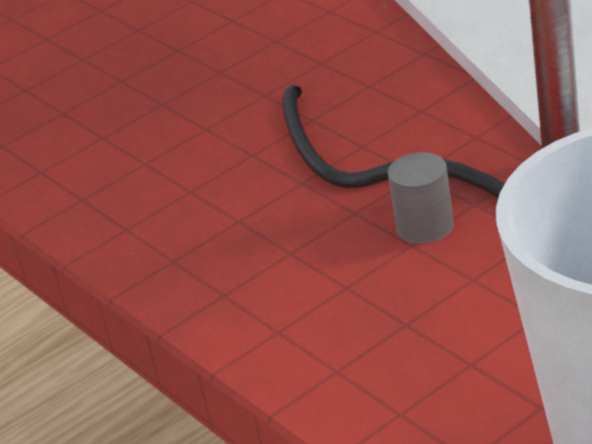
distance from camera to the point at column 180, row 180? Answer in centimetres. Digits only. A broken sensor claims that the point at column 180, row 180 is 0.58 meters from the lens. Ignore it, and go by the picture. 63.2
